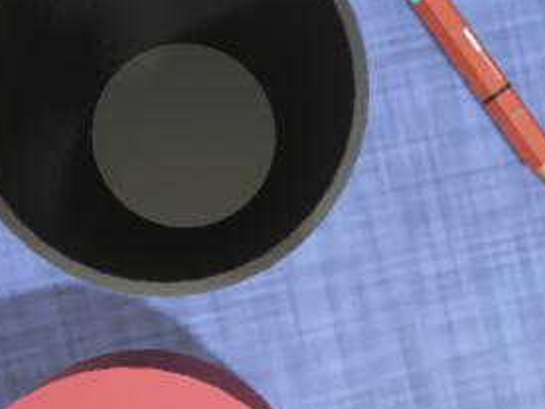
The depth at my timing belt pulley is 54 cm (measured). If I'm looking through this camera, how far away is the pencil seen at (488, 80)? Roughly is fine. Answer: 33 cm
